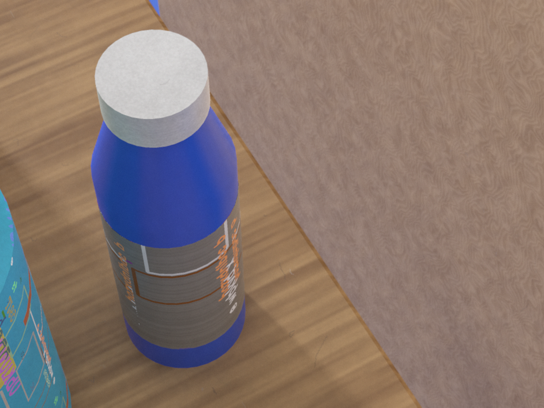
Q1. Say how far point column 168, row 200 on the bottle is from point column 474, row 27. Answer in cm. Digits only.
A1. 49

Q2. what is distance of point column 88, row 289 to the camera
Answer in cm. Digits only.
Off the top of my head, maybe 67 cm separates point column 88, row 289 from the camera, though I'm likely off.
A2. 47

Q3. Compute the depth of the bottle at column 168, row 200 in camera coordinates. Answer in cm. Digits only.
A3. 37

